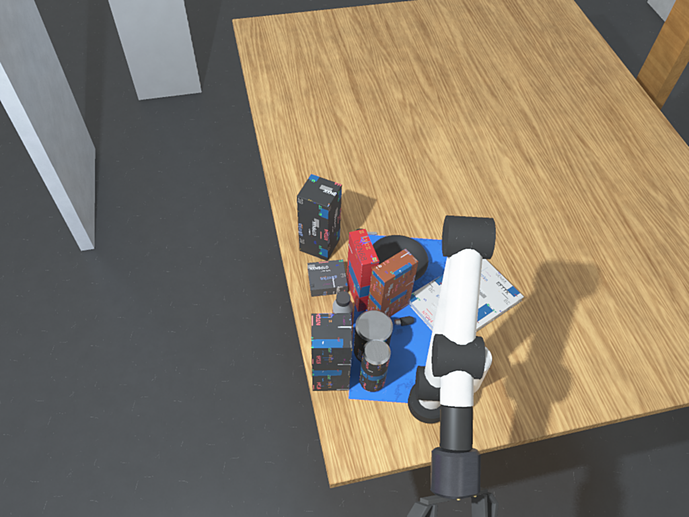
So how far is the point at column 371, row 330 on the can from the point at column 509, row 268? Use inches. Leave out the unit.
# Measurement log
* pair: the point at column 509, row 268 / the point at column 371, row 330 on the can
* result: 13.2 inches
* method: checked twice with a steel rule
13.2
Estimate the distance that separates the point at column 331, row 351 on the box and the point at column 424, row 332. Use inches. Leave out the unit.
9.3
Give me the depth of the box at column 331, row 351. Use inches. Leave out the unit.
34.2
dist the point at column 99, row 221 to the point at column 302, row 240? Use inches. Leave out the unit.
39
